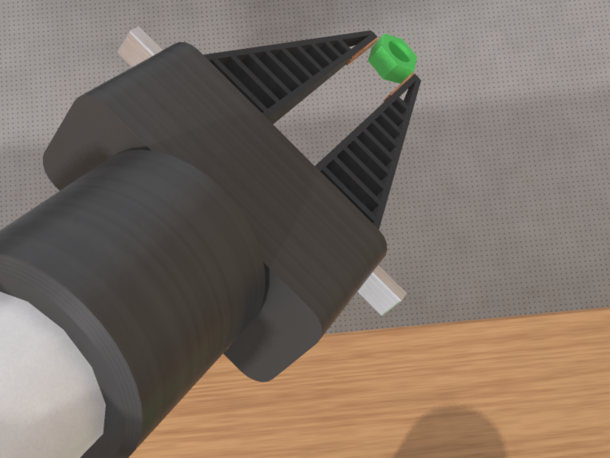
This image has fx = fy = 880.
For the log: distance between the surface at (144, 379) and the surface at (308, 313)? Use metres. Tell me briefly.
Roughly 0.064 m.
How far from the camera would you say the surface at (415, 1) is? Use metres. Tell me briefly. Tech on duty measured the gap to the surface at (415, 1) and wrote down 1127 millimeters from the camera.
1.127 m.
